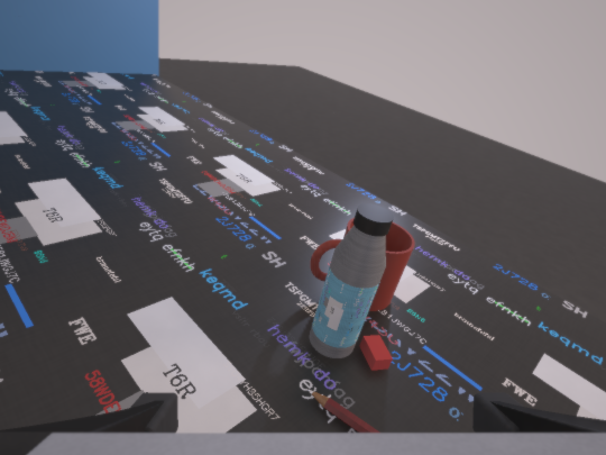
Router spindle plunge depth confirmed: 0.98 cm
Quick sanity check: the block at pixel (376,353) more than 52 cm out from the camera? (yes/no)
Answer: No.
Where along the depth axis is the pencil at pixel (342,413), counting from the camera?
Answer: 30.6 cm.
